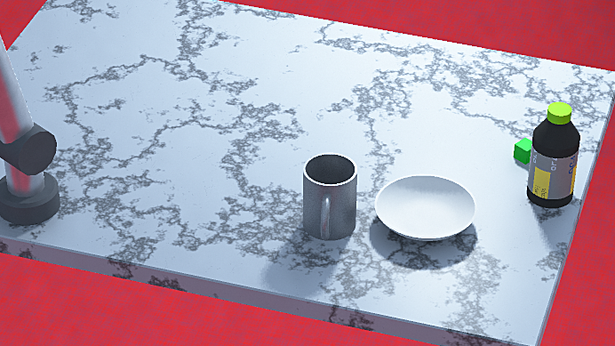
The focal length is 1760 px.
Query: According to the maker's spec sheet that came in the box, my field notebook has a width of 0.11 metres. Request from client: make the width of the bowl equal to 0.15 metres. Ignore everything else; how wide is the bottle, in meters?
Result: Around 0.06 metres
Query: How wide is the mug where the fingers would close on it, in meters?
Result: Around 0.06 metres
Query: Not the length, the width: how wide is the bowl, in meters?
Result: Around 0.13 metres
